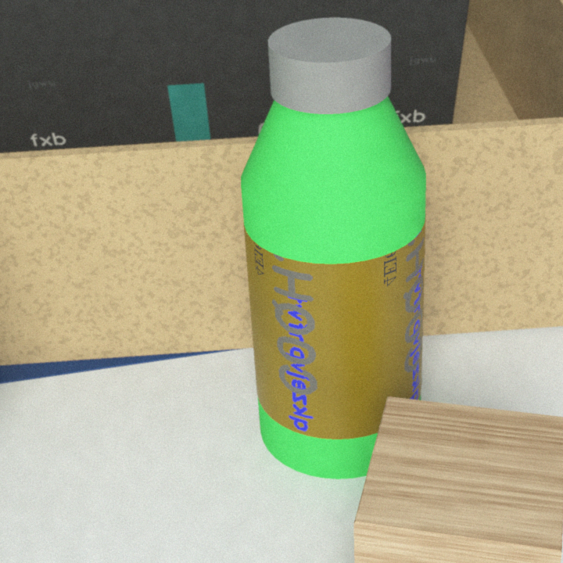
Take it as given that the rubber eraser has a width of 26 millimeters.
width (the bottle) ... 47 millimeters
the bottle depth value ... 275 millimeters
